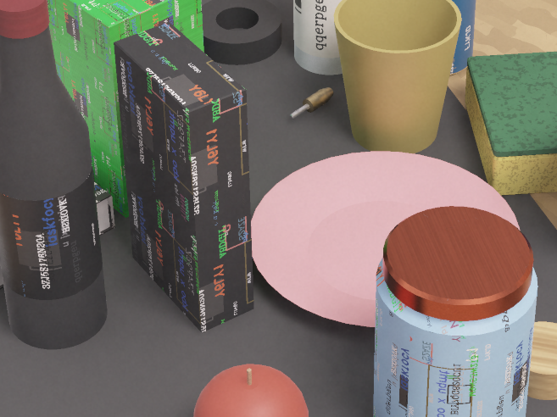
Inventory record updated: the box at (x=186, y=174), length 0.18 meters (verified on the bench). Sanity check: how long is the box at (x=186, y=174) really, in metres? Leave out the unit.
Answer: 0.18
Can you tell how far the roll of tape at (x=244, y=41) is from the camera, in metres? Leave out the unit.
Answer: 1.238
